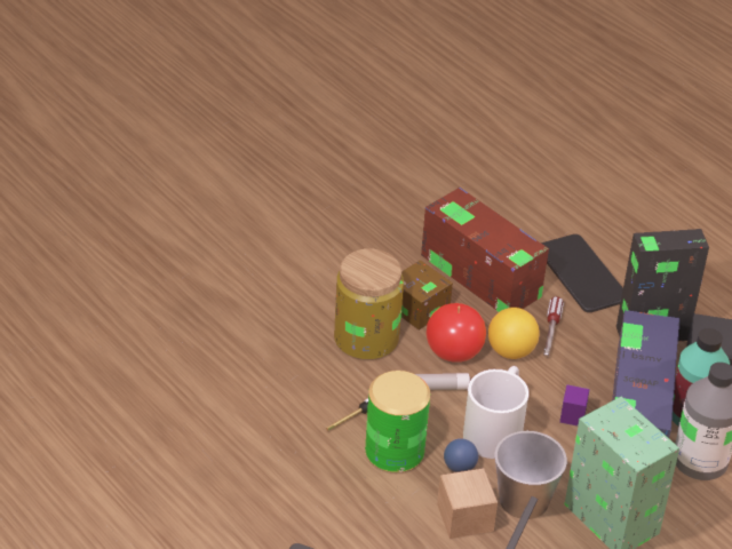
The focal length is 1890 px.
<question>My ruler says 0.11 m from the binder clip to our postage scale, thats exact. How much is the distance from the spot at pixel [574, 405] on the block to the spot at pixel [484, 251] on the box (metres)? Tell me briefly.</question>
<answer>It comes to 0.26 m.</answer>
